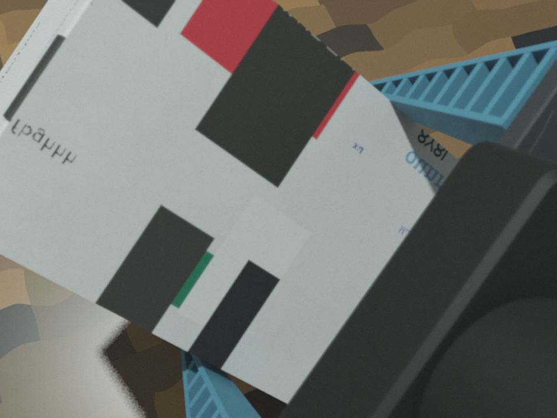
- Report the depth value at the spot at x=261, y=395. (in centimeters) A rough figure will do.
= 34
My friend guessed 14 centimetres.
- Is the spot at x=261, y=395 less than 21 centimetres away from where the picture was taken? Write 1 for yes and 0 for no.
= 0
